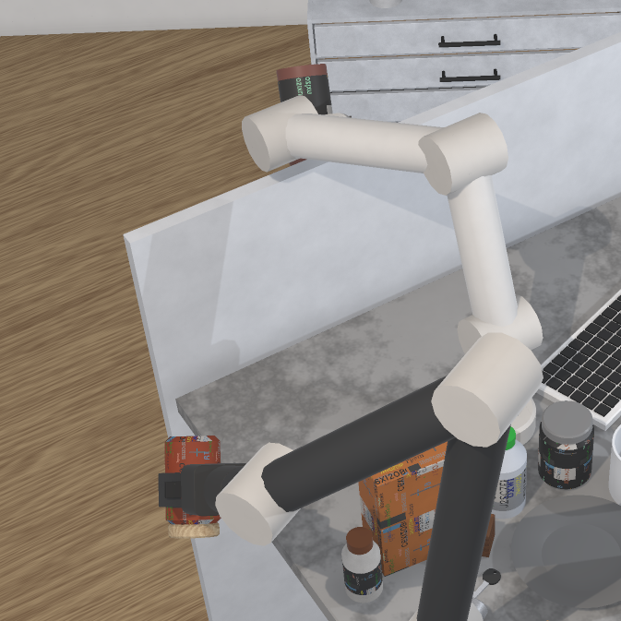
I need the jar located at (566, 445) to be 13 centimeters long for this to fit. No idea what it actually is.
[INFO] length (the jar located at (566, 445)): 11 centimeters
